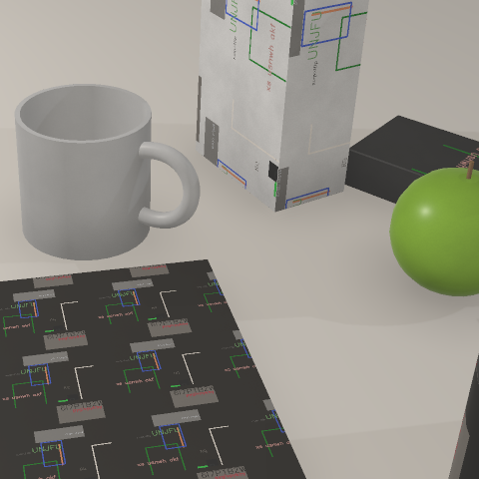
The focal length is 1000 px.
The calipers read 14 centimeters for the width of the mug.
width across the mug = 14 centimeters.
